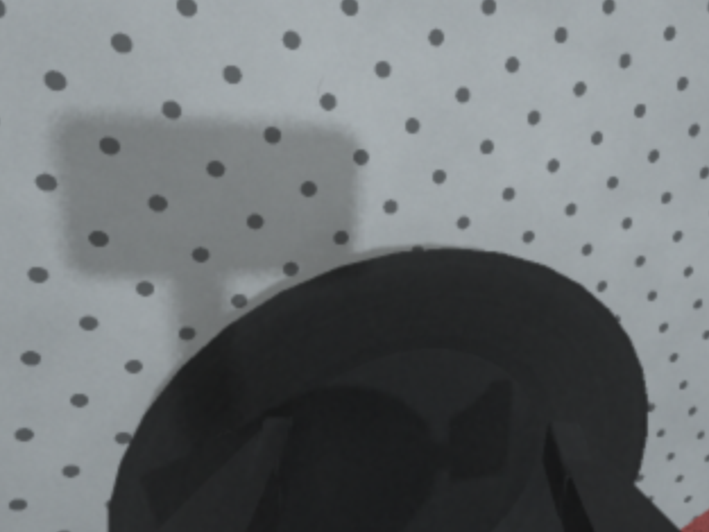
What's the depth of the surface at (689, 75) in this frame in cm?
About 13.4 cm
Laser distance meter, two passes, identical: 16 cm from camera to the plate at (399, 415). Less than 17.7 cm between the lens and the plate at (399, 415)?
Yes
